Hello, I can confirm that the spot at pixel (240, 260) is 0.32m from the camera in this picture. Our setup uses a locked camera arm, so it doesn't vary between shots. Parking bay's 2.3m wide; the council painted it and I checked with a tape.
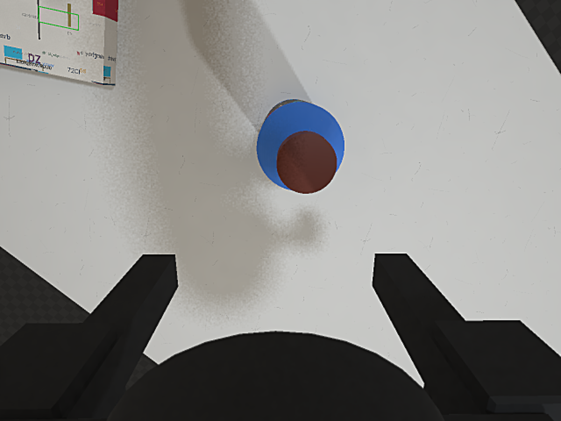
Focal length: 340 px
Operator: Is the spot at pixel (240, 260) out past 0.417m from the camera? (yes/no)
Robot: no
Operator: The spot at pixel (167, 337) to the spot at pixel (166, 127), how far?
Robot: 0.21m
